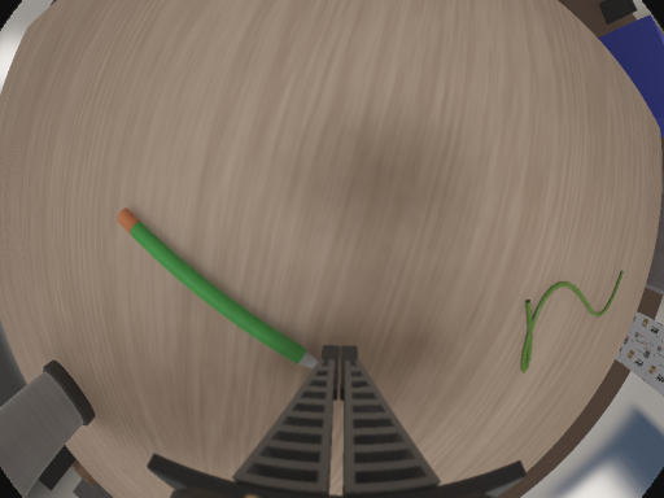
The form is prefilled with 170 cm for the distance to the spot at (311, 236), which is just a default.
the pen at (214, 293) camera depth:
10 cm
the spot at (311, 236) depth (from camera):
10.2 cm
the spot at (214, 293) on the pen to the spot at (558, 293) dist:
19.3 cm
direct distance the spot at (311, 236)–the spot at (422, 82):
8.5 cm
